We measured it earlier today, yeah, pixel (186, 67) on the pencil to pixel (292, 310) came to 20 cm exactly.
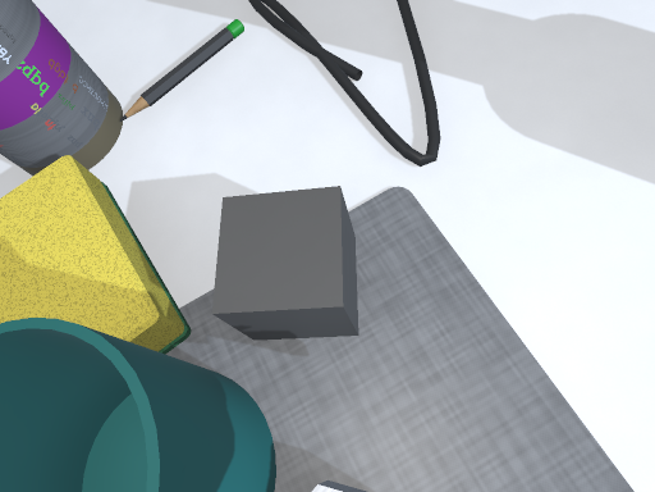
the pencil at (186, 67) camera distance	29 cm
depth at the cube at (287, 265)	18 cm
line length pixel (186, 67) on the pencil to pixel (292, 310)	20 cm
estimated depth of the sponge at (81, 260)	22 cm
